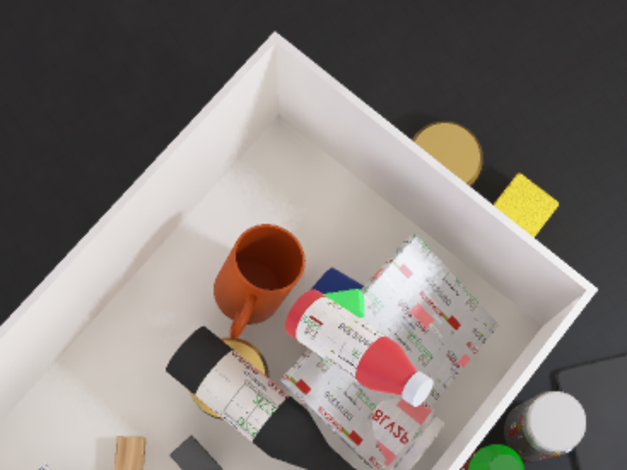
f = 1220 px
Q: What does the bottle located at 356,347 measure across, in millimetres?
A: 50 millimetres.
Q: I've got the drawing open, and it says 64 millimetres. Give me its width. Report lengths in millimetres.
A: 64 millimetres.
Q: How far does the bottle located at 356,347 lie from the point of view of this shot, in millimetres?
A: 1473 millimetres.
